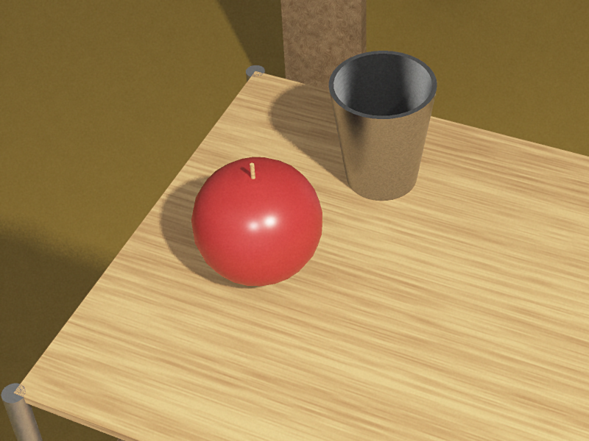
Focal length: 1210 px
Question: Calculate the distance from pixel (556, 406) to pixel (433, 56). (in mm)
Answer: approx. 2202 mm

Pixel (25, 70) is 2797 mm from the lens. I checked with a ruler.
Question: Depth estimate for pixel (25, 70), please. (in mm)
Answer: 2797 mm

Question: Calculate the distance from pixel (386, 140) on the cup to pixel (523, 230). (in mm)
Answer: approx. 103 mm

